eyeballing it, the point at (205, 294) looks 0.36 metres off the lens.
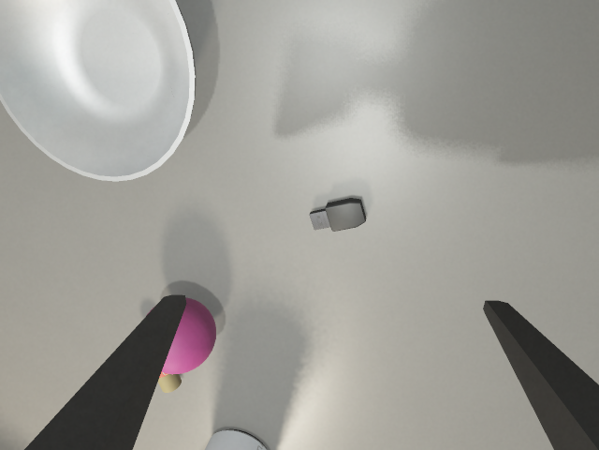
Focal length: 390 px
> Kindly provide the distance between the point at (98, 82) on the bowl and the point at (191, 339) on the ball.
0.184 metres
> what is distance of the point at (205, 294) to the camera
0.316 metres
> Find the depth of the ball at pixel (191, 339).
0.278 metres
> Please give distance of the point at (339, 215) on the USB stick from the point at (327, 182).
0.022 metres
